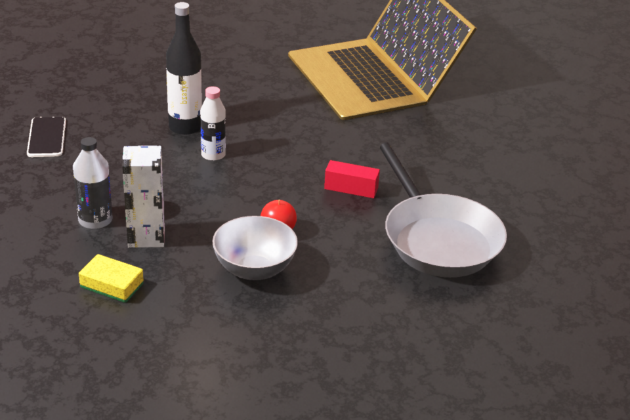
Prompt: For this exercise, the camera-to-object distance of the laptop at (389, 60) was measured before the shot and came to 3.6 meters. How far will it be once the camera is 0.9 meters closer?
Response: 2.7 meters.

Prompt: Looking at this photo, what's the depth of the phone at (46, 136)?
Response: Around 3.17 meters.

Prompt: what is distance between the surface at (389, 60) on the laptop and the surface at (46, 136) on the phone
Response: Around 1.11 meters.

